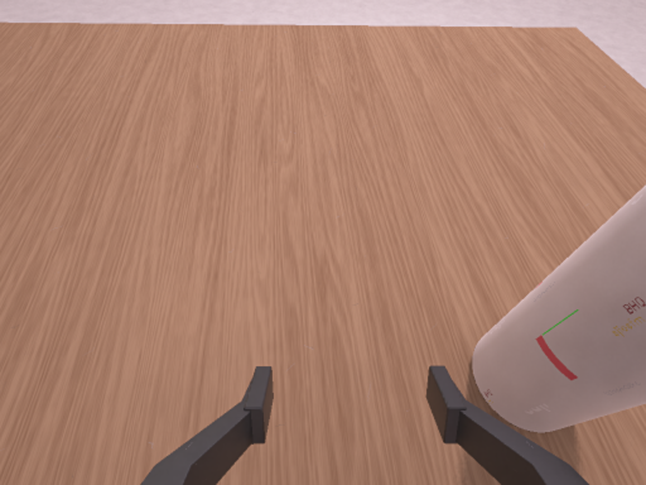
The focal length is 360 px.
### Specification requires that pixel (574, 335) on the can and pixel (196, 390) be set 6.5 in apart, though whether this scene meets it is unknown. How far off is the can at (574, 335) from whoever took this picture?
The camera is 4.7 in from the can at (574, 335).

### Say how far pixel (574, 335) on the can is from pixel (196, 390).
Close to 6.6 in.

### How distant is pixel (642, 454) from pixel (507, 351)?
About 3.7 in, straight-line.

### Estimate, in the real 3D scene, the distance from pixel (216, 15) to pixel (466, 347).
Estimated: 96.6 in.

